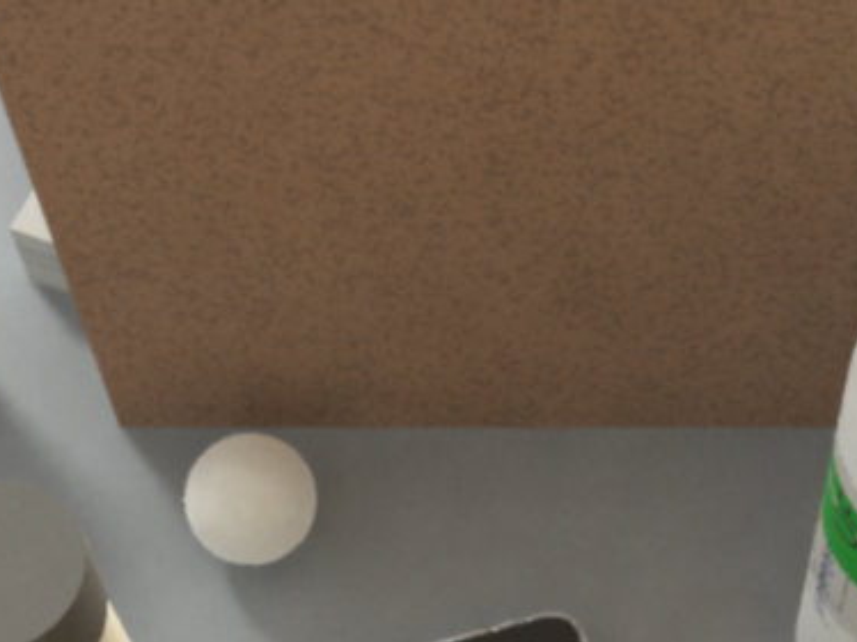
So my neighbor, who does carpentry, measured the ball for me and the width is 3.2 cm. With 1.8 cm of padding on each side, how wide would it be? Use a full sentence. It works out to 6.8 cm.
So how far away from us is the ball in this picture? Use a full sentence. The range from the camera to the ball is 52.4 cm.
